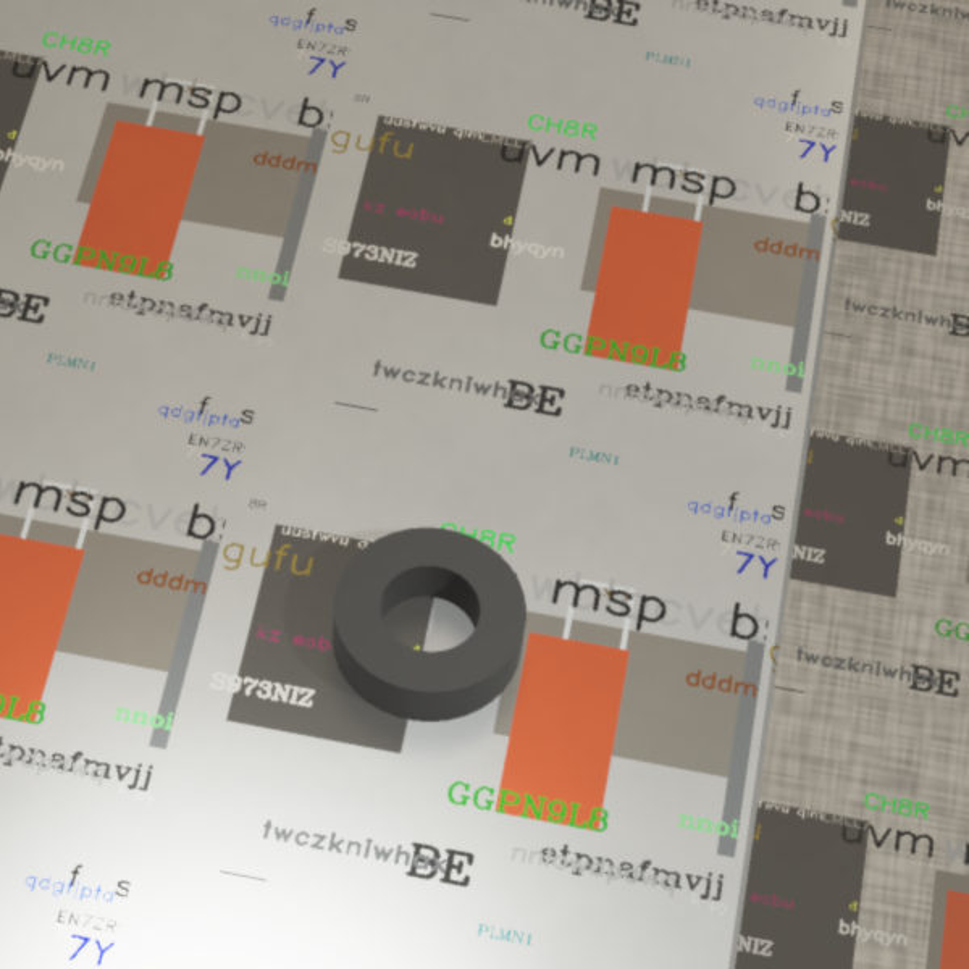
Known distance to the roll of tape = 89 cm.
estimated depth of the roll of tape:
89 cm
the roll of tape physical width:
5.5 cm
